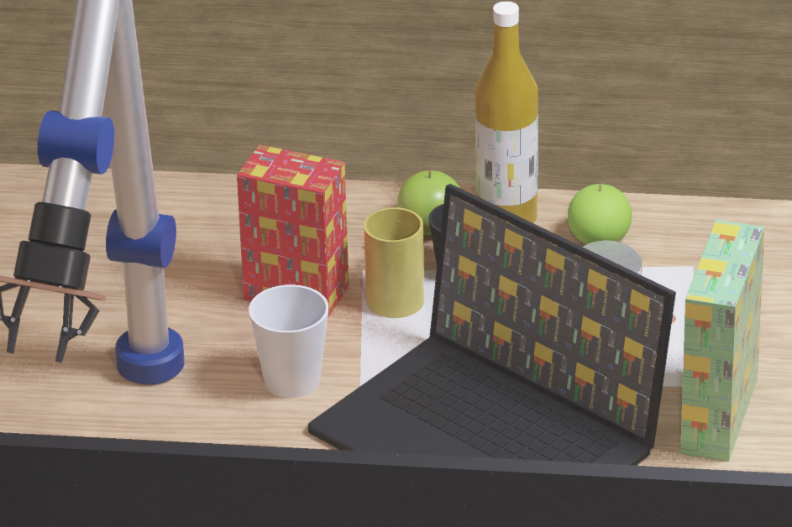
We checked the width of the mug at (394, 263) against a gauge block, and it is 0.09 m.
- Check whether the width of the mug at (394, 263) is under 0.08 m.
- no
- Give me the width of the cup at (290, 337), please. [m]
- 0.11 m
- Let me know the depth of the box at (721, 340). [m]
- 5.46 m
